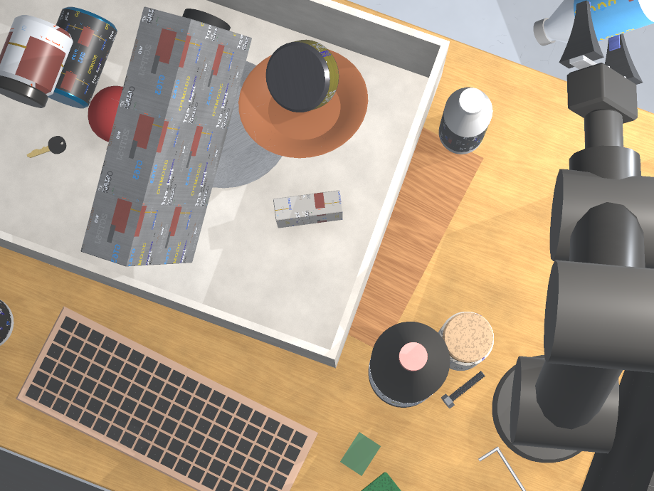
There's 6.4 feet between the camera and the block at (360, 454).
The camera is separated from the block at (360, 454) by 6.4 feet.
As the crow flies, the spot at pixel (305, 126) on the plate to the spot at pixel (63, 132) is 1.1 feet.
